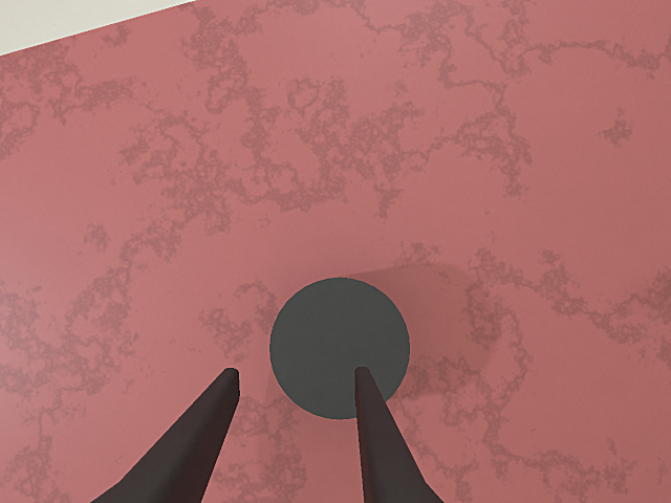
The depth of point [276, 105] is 19.5 centimeters.
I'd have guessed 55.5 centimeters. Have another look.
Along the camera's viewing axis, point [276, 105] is 19.5 centimeters out.
